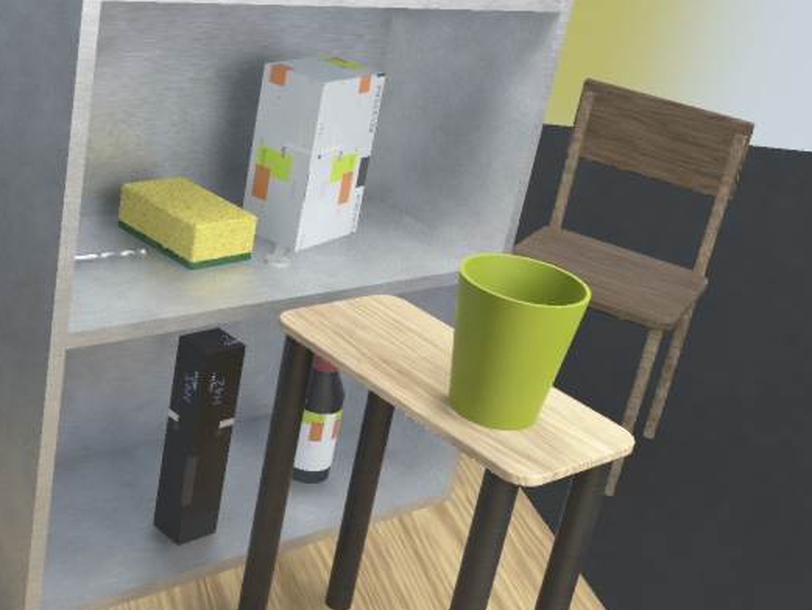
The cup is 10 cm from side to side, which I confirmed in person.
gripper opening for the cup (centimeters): 10
